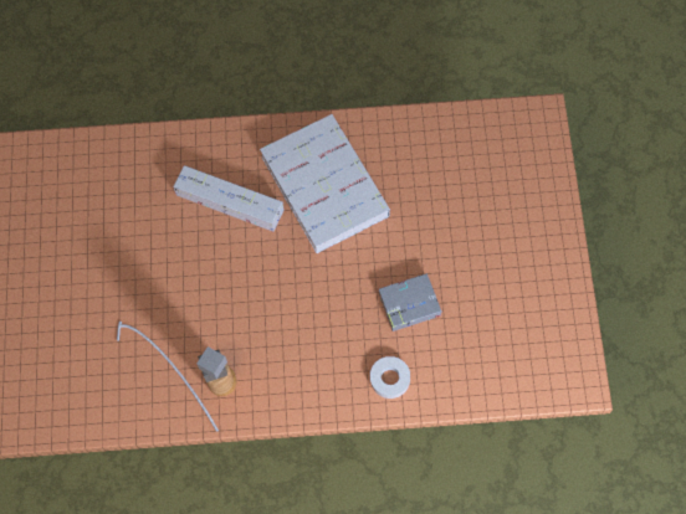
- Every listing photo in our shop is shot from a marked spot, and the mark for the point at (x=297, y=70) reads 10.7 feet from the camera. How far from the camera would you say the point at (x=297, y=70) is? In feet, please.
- 10.7 feet
